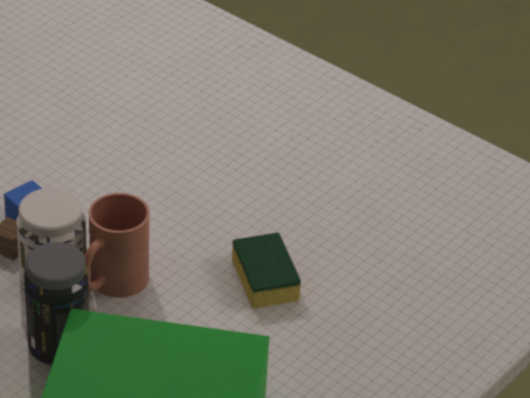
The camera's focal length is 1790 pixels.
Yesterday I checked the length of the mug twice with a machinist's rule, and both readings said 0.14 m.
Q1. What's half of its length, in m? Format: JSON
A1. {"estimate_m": 0.07}

